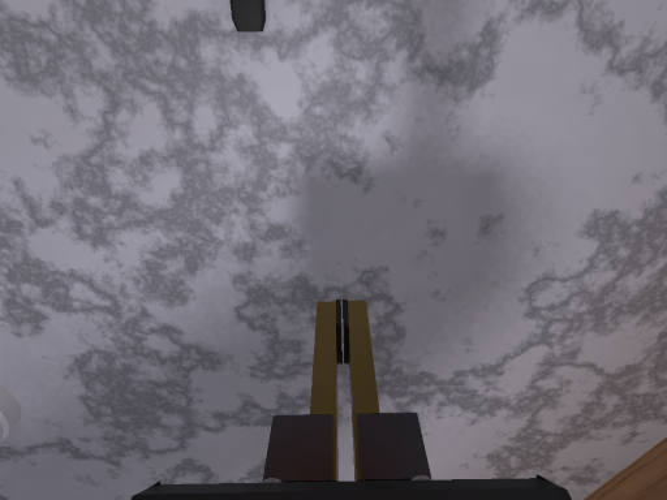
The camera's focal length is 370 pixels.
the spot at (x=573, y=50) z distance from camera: 0.22 meters
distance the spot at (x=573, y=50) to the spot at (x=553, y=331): 0.23 meters
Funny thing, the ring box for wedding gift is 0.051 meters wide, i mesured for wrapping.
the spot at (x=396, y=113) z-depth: 0.24 meters
